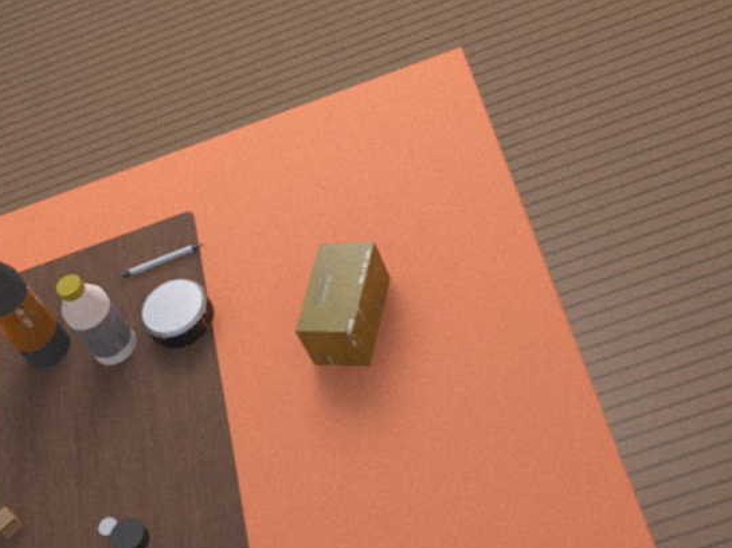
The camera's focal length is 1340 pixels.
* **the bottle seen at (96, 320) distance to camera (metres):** 1.57
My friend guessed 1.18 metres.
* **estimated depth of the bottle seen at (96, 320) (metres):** 1.57
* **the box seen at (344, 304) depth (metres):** 1.49
